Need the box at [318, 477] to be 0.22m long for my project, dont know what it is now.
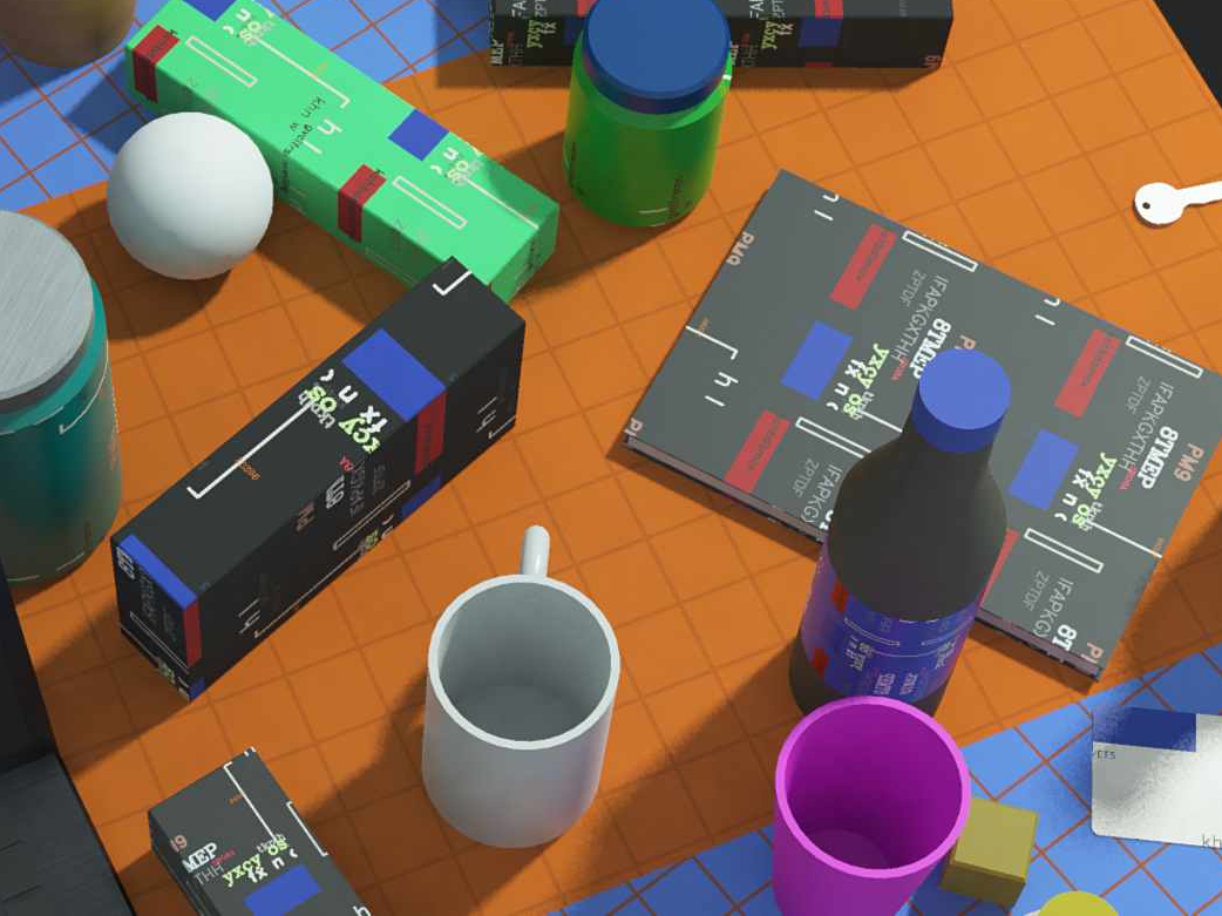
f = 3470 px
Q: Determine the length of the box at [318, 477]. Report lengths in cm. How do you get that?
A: Depth ≈ 131.2 cm
Endpoints: (128, 638), (513, 309)
Apparent size = √((513 − 128)² + (638 − 309)²) = 506 px
True size = depth × apparent size / focal length = 131.2 × 506 / 3470 = 19.1 cm
